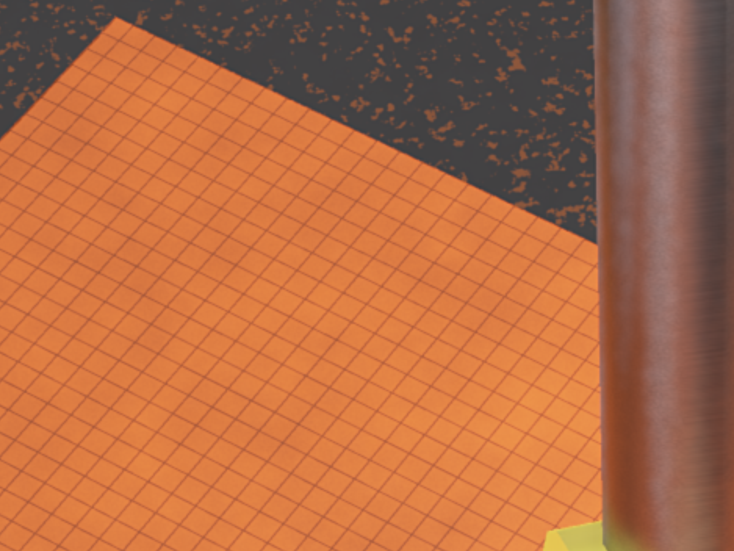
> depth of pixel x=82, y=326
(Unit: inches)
~61.8 inches.
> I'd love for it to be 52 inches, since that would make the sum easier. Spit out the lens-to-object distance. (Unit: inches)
~61.8 inches.
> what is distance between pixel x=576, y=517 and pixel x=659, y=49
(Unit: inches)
~13.9 inches.
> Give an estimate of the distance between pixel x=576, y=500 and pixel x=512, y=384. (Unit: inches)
~2.1 inches.
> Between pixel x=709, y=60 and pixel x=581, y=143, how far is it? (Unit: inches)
~55.3 inches.
